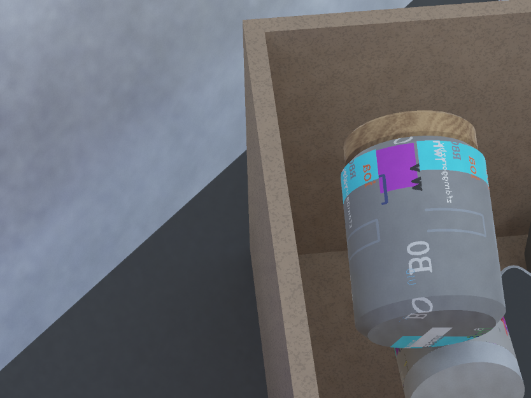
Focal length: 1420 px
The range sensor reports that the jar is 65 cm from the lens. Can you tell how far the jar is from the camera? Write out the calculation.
Distance: about 65.0 cm, as given
So the depth is 65.0 cm.
